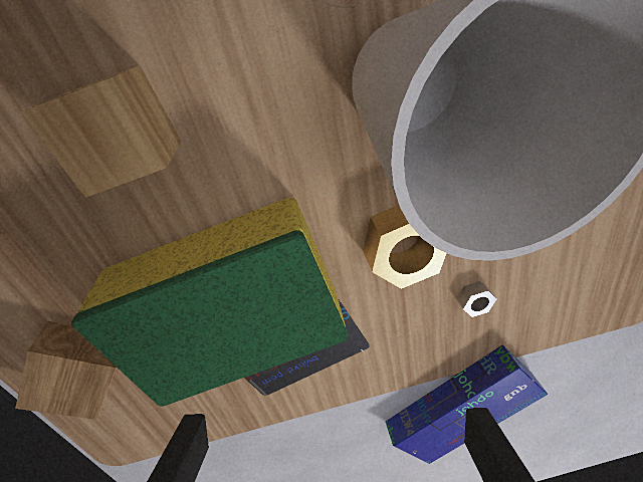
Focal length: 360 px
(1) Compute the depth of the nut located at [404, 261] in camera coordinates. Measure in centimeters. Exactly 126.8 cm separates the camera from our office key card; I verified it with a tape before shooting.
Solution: Approximately 20.5 cm
